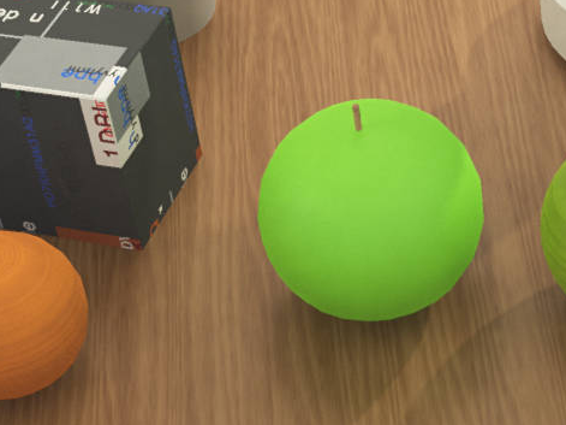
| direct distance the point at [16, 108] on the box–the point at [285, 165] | 11 cm |
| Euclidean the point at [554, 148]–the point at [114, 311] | 19 cm |
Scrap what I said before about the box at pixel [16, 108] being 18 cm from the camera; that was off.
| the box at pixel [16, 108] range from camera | 73 cm |
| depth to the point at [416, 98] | 81 cm |
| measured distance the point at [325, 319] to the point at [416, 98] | 13 cm |
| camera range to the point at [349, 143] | 67 cm |
